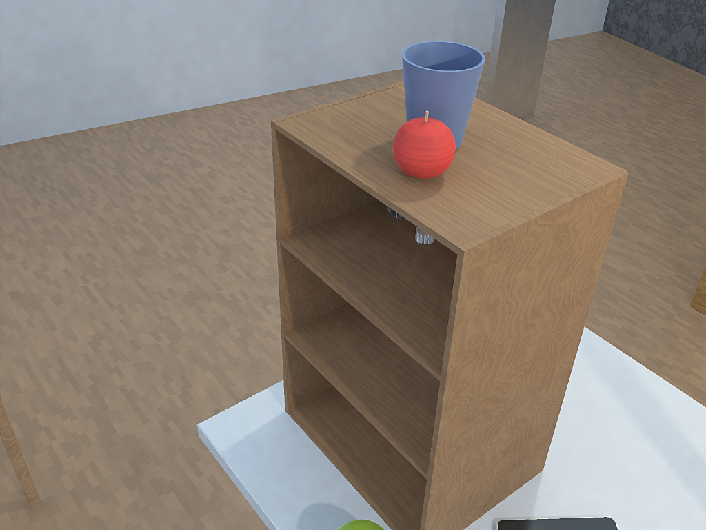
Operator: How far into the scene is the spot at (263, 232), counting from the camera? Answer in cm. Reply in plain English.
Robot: It's 262.9cm away.
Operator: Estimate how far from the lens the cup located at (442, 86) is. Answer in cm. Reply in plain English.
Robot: Estimated at 69.6cm.
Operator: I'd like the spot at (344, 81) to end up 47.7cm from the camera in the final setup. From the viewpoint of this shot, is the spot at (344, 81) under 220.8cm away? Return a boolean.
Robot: False
